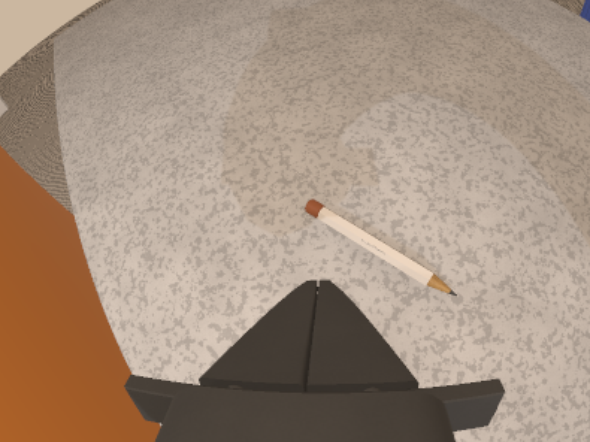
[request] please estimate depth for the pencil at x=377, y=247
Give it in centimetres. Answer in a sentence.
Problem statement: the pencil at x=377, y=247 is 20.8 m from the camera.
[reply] That 20.8 m doesn't fit this picture. I'd estimate 20.8 centimeters.
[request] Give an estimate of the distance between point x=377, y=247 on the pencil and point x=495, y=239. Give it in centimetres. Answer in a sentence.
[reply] That's roughly 8.6 centimeters.
